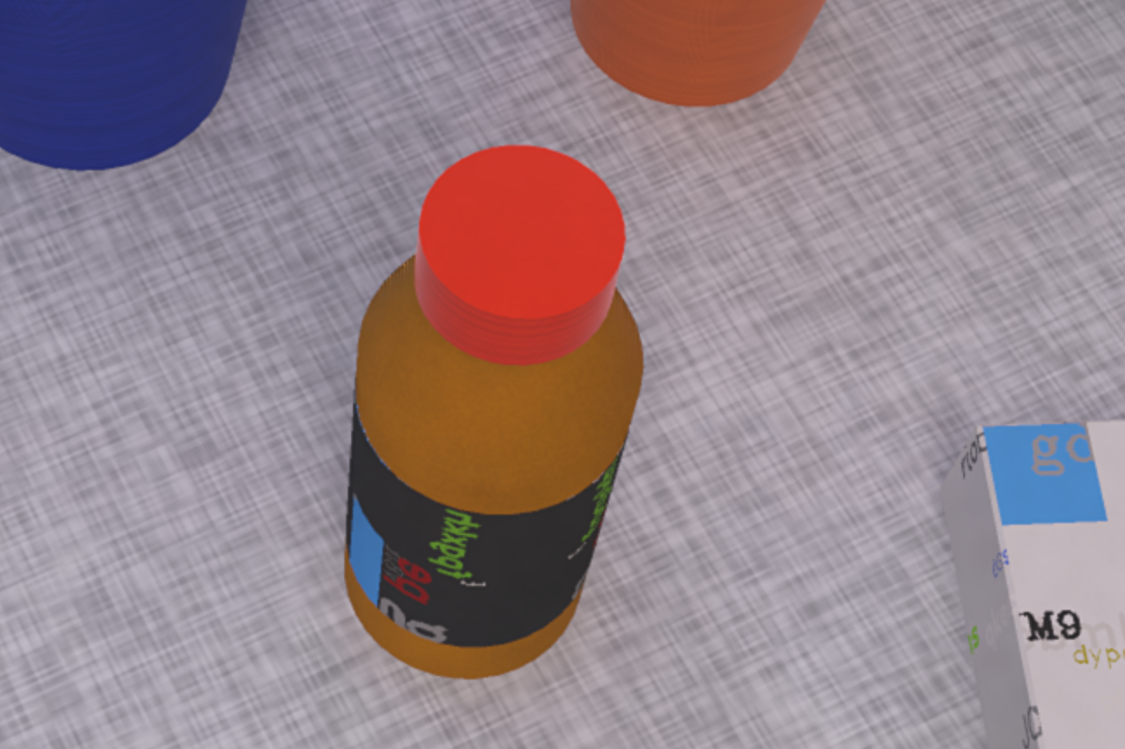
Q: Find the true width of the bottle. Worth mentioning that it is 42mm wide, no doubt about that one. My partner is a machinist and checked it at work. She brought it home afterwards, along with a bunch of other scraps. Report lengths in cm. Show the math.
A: Real size = 4.2 cm (from the question)
Answer: 4.2 cm
